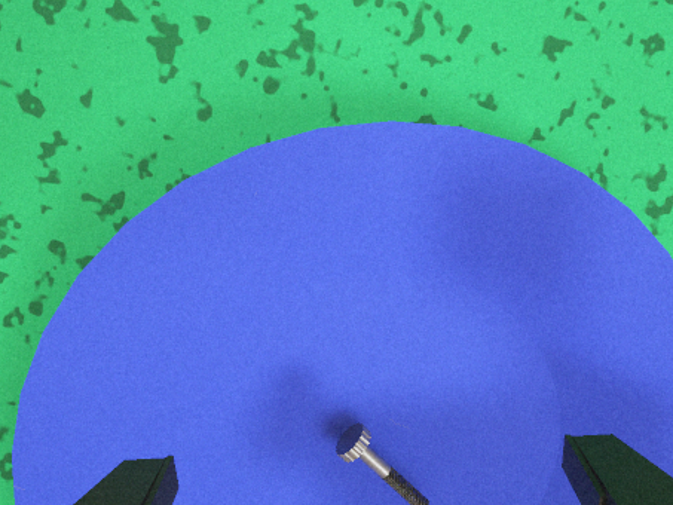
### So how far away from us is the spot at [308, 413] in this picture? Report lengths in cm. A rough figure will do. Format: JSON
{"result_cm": 21}

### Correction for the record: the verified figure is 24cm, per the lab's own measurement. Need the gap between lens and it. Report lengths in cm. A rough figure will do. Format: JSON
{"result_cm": 24}

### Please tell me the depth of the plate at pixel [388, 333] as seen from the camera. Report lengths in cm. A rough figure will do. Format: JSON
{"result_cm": 23}

